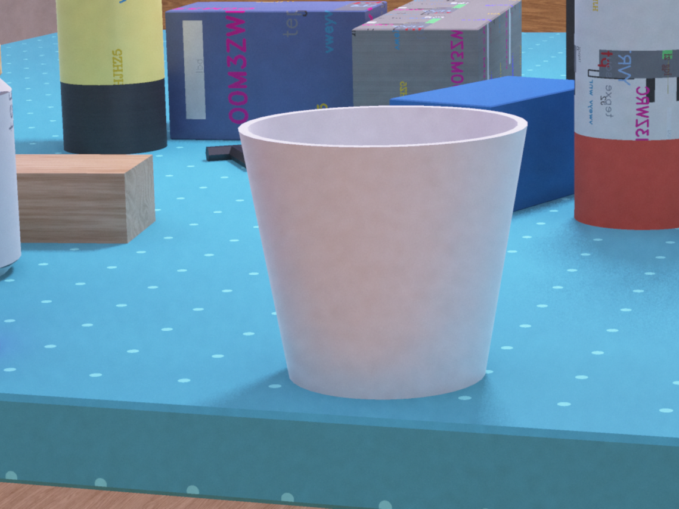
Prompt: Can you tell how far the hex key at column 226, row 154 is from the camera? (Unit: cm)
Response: 106 cm

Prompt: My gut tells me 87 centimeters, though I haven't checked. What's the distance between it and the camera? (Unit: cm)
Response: 106 cm

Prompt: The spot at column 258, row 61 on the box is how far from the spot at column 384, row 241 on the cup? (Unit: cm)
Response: 55.9 cm

